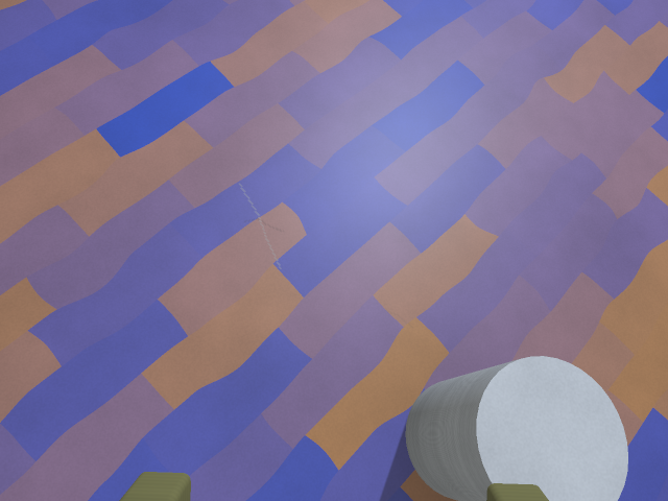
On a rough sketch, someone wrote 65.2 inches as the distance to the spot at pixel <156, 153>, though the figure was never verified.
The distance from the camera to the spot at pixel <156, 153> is 8.6 inches.
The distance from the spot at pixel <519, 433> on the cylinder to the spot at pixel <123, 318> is 5.8 inches.
